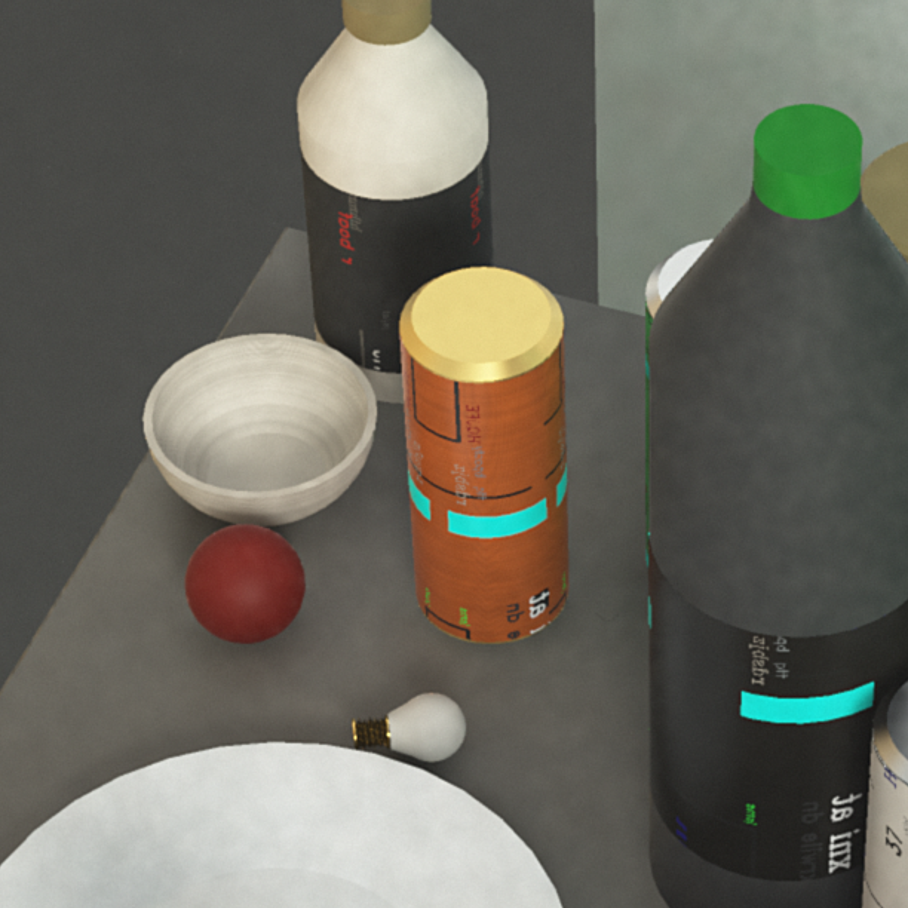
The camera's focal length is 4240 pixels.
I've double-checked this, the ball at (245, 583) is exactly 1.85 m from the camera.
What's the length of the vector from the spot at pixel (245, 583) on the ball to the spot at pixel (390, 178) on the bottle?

0.19 m

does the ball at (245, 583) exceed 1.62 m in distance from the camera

Yes

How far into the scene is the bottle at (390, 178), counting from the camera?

1.89 m

